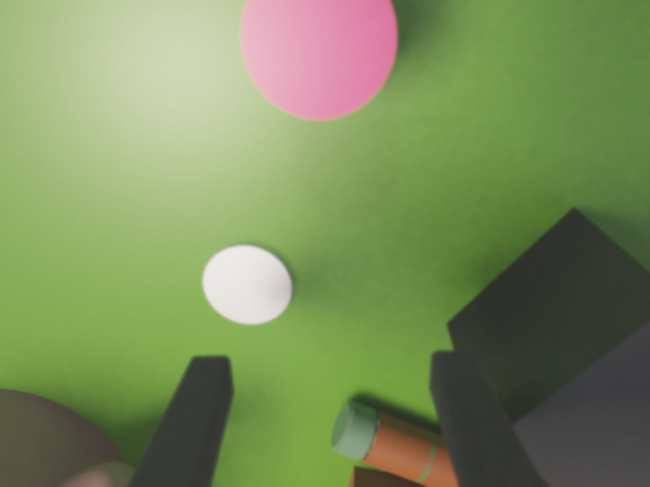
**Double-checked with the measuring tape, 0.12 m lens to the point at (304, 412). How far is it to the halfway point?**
0.06 m

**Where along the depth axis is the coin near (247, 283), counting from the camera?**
0.1 m

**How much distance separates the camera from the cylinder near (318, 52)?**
0.06 m

